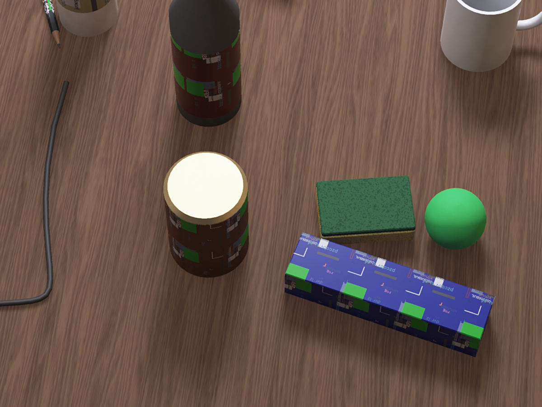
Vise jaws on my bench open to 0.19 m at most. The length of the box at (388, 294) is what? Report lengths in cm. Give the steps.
Distance from the camera ≈ 140.3 cm
Edges: (290, 261), (485, 326)
Apparent size = √((485 - 290)² + (326 - 261)²) = 206 px
Focal length ≈ 1570 px
Real size = distance from the camera × apparent size / focal length = 140.3 × 206 / 1570 = 18.4 cm
